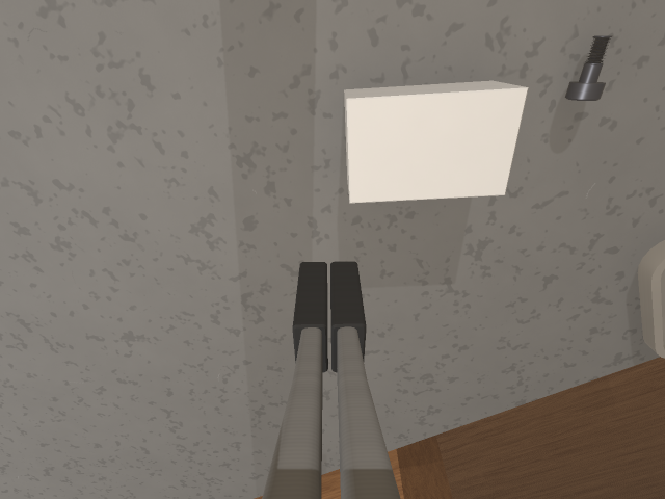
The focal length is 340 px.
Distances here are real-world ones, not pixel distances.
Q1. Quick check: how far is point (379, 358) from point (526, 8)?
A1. 302 millimetres.

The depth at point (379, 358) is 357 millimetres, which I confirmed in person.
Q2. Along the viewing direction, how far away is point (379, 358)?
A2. 357 millimetres.

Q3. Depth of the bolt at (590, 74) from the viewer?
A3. 208 millimetres.

